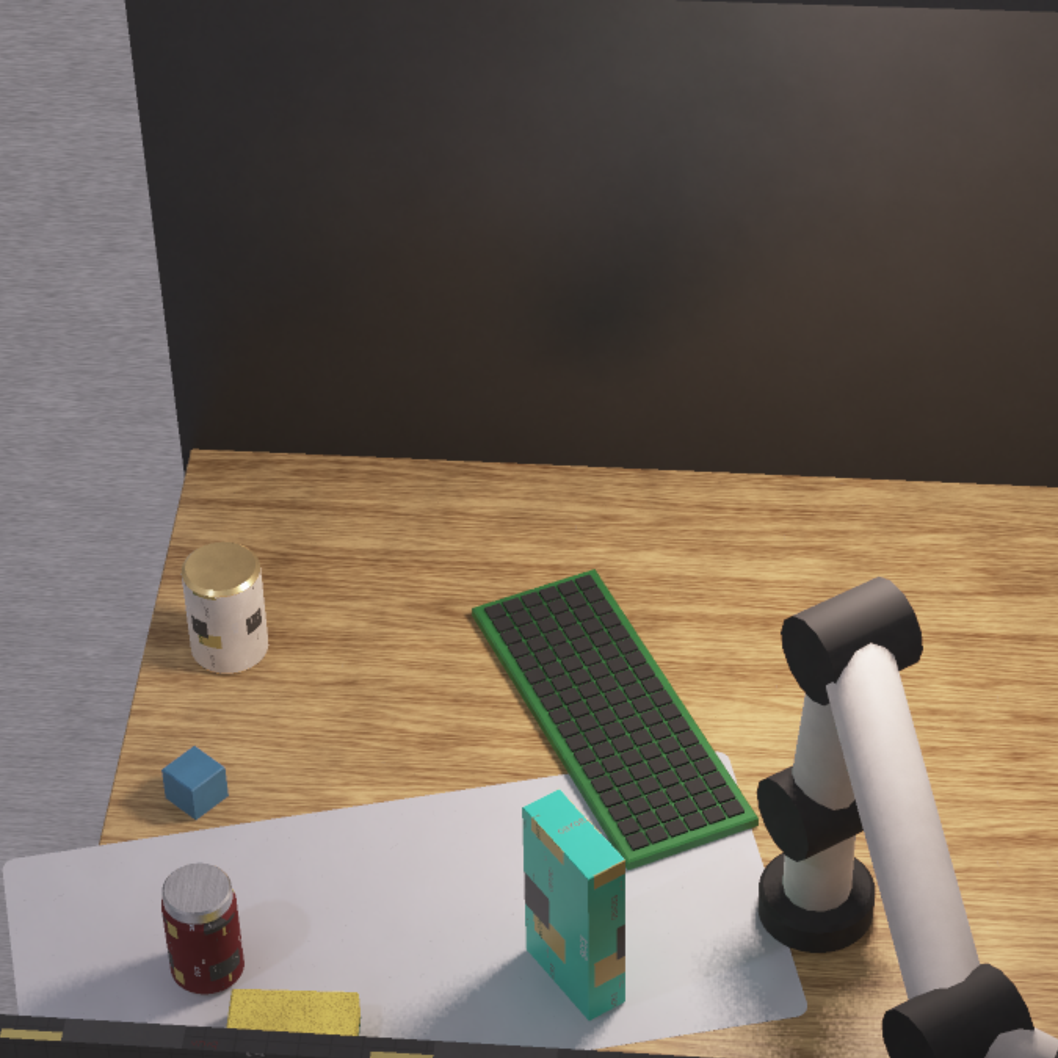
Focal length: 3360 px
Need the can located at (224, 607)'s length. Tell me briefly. 0.13 m end to end.
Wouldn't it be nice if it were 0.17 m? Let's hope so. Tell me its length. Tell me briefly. around 0.13 m
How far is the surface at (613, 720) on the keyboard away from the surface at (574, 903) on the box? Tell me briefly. Approximately 0.35 m.
